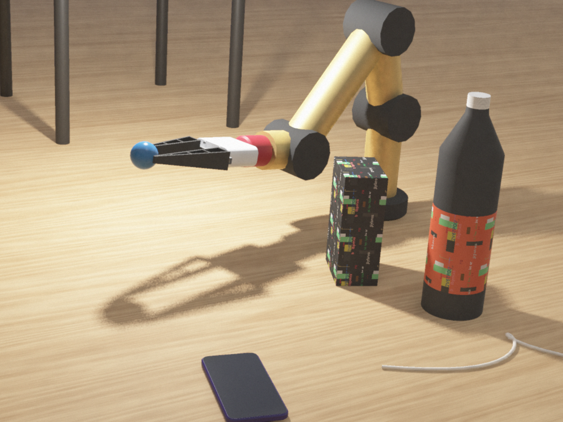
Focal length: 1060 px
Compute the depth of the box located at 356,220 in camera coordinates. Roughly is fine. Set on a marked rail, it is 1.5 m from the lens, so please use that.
1.5 m
